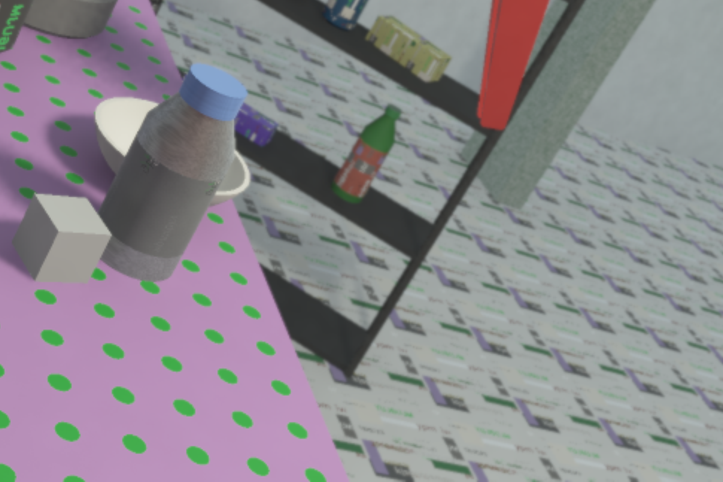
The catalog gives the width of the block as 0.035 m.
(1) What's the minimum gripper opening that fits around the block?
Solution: 0.035 m
